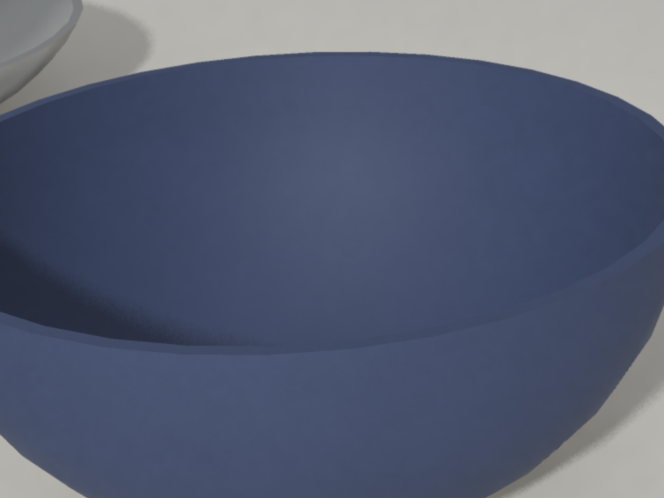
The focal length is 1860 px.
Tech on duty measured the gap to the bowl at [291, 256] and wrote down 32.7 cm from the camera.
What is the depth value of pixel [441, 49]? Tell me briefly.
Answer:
Depth: 48.2 cm.
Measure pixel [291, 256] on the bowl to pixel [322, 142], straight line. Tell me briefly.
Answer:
Straight line: 2.1 cm.
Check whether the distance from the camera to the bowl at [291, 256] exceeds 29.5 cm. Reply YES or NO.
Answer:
YES
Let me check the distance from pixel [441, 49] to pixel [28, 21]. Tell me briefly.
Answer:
10.6 cm
